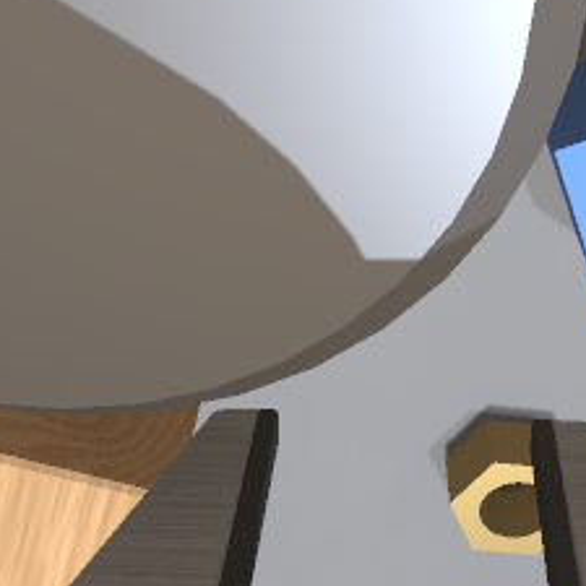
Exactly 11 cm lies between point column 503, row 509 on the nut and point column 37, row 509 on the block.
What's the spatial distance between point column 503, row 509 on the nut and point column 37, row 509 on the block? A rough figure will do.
11 cm
